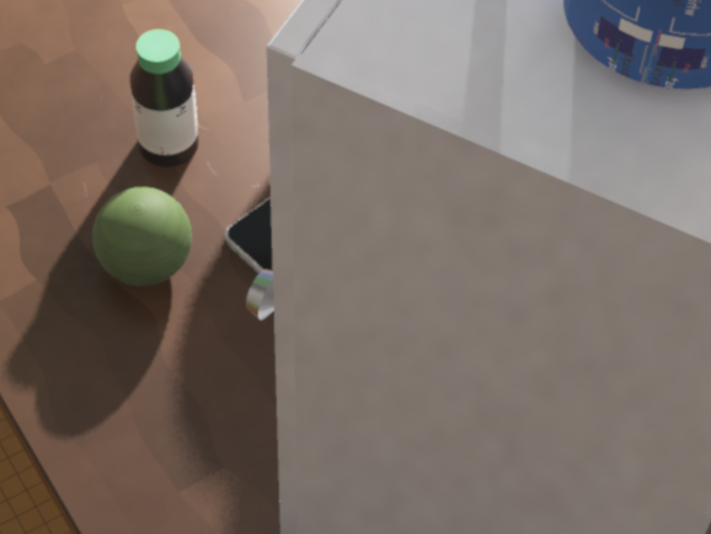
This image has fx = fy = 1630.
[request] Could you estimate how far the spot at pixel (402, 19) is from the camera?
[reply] 67.6 centimeters
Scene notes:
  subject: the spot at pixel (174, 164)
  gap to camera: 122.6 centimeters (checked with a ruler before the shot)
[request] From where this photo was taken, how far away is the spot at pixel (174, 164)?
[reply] 122.6 centimeters
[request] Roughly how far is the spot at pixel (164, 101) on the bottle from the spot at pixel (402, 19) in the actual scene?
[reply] 51.5 centimeters
